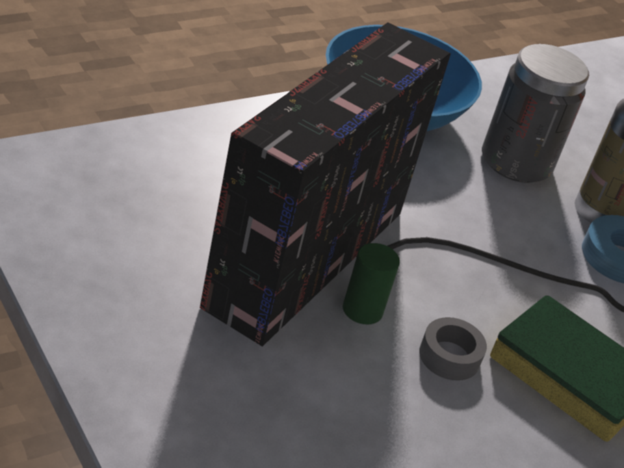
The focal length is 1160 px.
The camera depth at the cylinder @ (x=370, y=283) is 0.89 metres.
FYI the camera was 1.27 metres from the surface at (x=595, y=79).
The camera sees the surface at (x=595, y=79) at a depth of 1.27 metres.
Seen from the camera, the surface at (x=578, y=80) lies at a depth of 1.03 metres.
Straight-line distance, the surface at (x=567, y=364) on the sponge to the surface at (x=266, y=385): 0.23 metres.
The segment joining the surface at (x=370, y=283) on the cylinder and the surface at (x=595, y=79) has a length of 0.51 metres.
